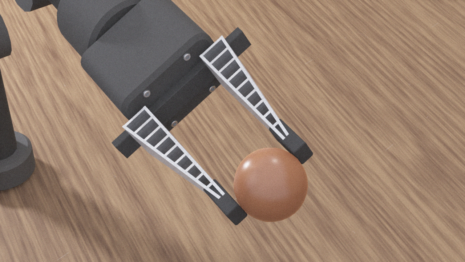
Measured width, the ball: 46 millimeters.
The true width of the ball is 46 millimeters.
